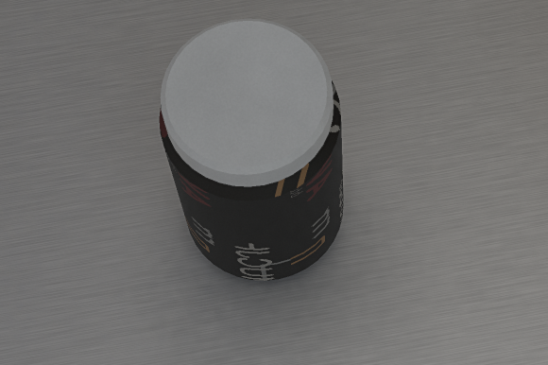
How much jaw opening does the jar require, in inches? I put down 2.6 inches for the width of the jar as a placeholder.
2.5
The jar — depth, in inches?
20.7
